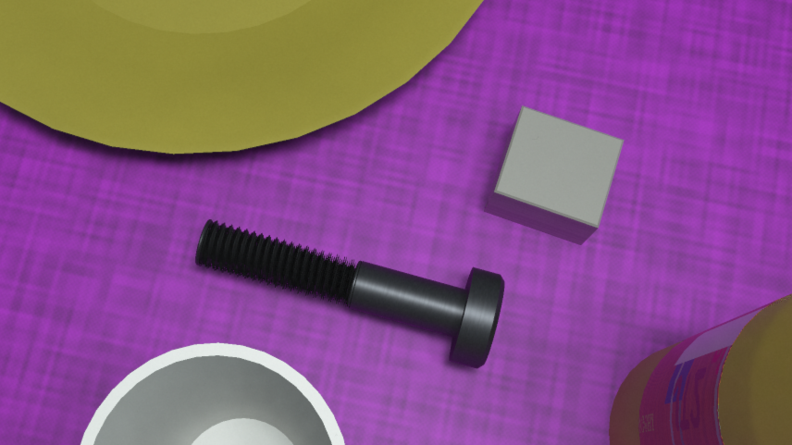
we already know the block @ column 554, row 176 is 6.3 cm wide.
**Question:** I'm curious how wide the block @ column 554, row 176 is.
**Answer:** 6.3 cm

